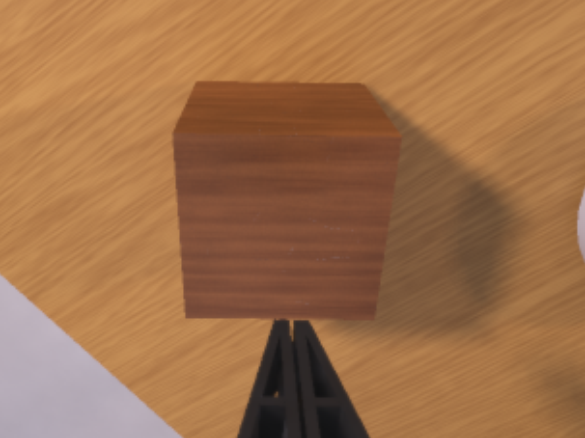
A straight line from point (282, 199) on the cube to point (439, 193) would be 10 centimeters long.
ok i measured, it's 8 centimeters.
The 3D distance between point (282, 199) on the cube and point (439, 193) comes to 8 centimeters.
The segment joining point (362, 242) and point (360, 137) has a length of 3 centimeters.
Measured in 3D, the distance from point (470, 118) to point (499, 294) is 7 centimeters.
